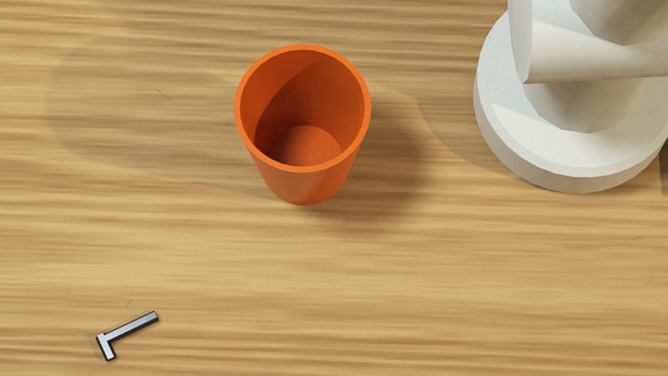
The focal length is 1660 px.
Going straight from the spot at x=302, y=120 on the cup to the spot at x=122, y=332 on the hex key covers 0.15 meters.
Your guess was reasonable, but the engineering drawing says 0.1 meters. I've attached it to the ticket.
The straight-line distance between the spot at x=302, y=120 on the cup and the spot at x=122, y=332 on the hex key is 0.1 meters.
